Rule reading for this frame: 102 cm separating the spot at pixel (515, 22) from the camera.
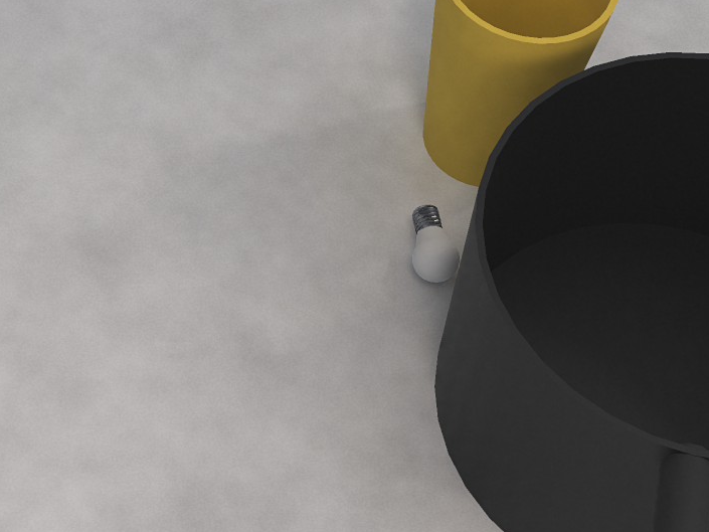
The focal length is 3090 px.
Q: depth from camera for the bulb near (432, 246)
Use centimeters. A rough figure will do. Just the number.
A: 99
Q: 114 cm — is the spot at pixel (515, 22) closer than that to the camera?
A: yes
